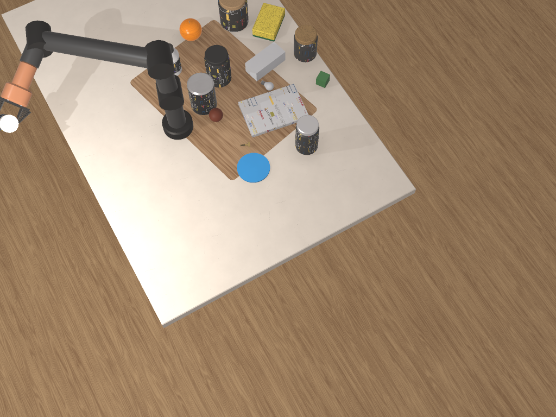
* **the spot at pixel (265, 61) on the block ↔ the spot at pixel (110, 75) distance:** 0.5 m.
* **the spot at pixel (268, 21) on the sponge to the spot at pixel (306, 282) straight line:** 1 m.
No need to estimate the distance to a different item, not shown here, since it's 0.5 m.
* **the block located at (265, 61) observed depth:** 2.2 m.
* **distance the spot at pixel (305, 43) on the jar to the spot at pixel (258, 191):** 0.4 m.
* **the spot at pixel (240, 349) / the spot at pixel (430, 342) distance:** 0.7 m.
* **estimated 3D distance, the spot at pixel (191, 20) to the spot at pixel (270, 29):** 0.2 m.
